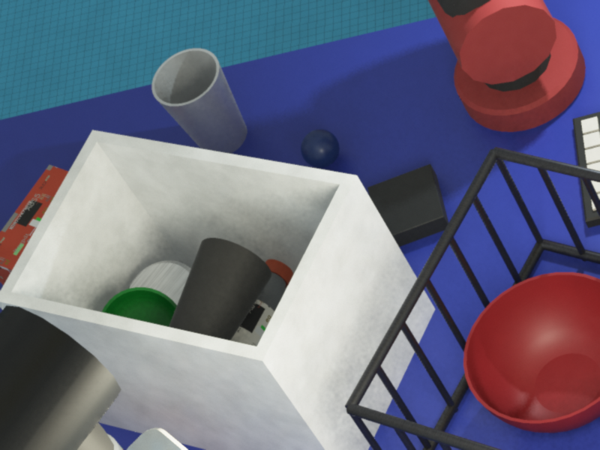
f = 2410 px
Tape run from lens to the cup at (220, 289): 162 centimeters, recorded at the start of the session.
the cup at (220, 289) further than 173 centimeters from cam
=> No.
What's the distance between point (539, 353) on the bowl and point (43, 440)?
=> 62 centimeters.
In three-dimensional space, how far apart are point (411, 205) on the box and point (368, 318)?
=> 15 centimeters.
